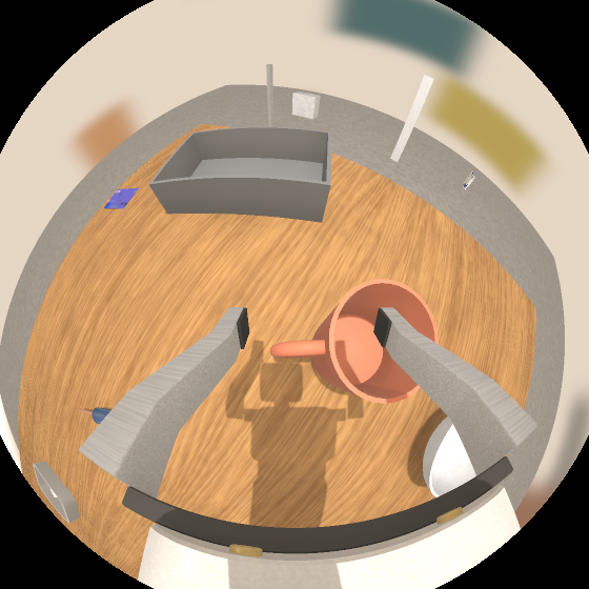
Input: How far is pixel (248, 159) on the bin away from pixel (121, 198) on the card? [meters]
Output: about 0.273 m
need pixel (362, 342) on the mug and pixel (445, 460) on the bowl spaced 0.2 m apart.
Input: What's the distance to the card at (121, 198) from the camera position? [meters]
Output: about 0.27 m
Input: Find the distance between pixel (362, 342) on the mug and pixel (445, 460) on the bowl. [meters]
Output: about 0.212 m
